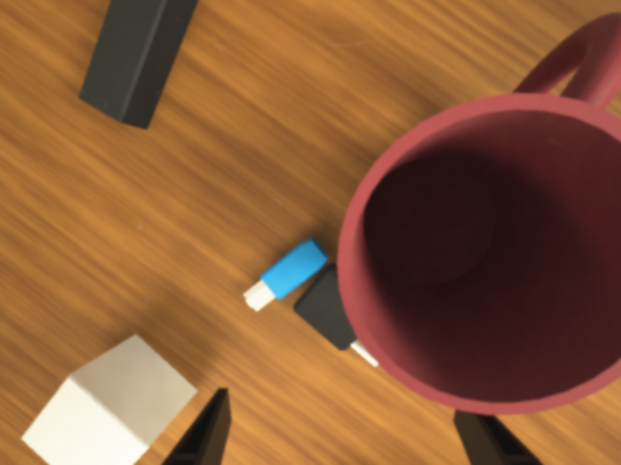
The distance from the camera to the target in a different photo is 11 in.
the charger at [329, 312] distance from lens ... 7.1 in
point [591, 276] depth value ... 3.7 in
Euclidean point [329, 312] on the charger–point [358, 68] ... 4.7 in
